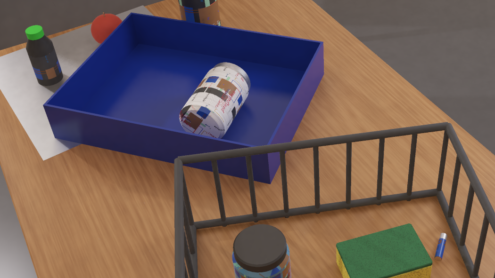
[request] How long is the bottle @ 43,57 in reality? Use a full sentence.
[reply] The overall length of the bottle @ 43,57 works out to 119 mm.
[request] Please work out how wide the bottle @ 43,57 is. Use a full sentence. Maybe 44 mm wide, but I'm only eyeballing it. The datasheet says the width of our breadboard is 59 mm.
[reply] Measured across, the bottle @ 43,57 comes to 46 mm.
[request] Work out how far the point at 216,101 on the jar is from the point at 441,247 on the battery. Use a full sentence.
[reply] Between the point at 216,101 on the jar and the point at 441,247 on the battery, the distance is 427 mm.
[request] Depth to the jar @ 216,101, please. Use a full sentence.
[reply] The camera sees the jar @ 216,101 at a depth of 1111 mm.
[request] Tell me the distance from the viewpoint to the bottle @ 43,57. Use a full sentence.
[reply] In camera coordinates, the bottle @ 43,57 has a depth of 1250 mm.
